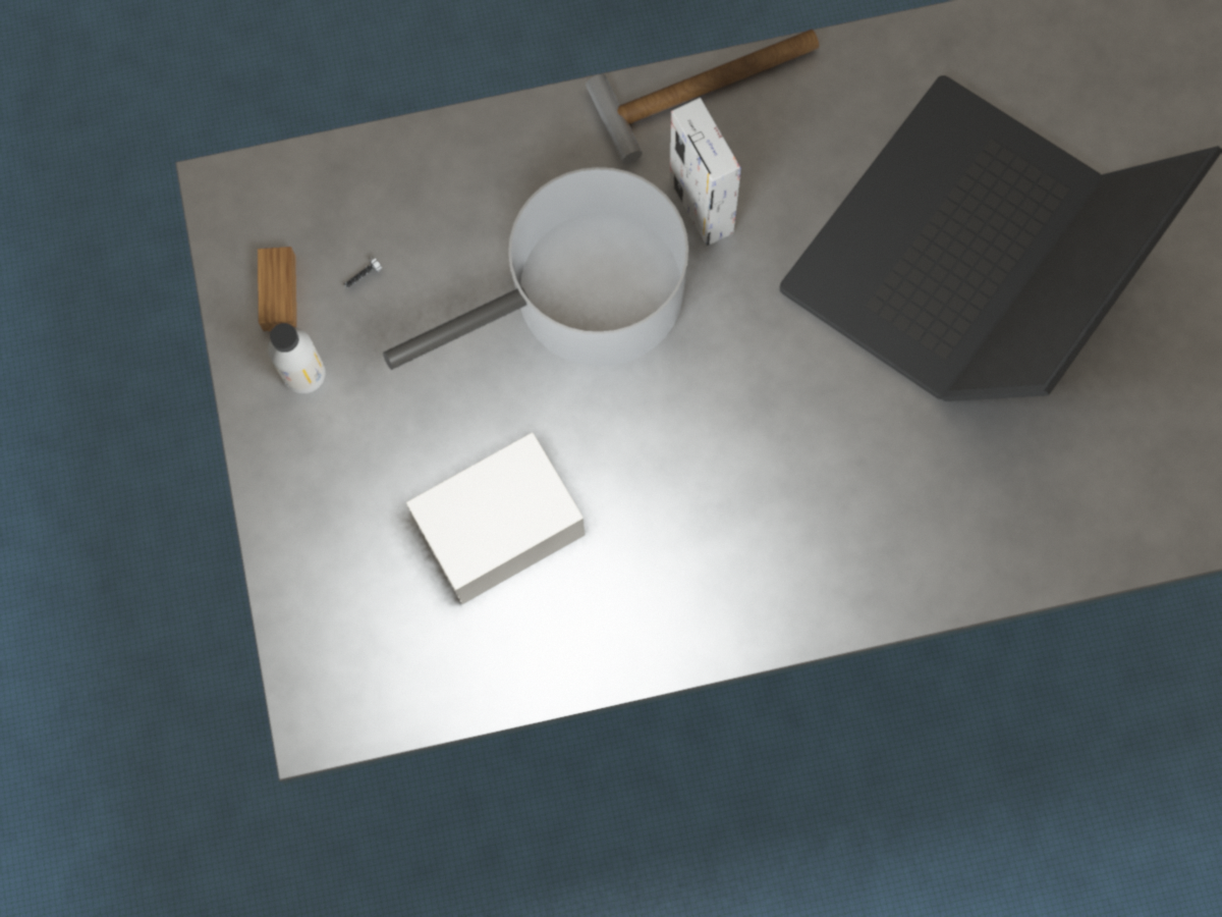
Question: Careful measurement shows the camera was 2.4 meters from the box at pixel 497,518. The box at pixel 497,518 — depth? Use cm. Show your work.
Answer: Depth = 240.0 cm, as given
There's nothing to calculate: the depth is 240.0 cm.
